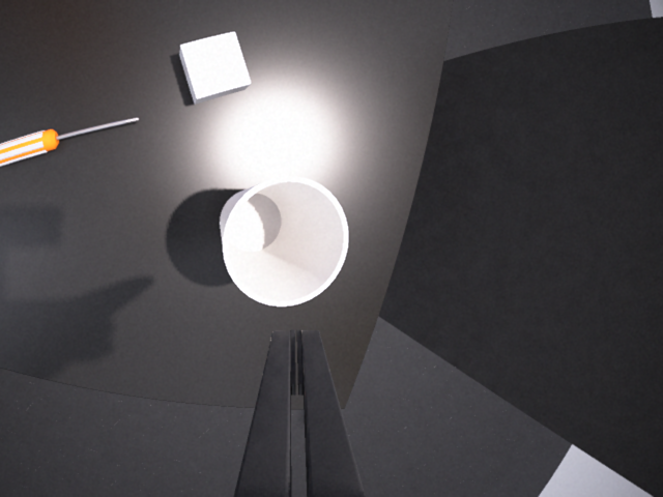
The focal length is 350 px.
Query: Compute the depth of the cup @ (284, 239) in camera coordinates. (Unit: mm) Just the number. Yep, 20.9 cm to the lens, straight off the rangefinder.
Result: 209
